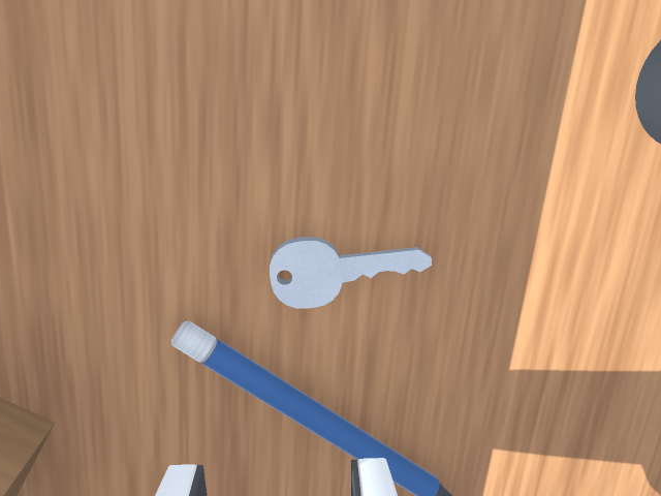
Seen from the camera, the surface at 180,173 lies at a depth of 13.1 centimeters.
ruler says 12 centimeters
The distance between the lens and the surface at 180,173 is 12 centimeters.
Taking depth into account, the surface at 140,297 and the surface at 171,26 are 6.1 centimeters apart.
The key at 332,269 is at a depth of 12.5 centimeters.
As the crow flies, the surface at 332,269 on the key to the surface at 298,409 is 3.6 centimeters.
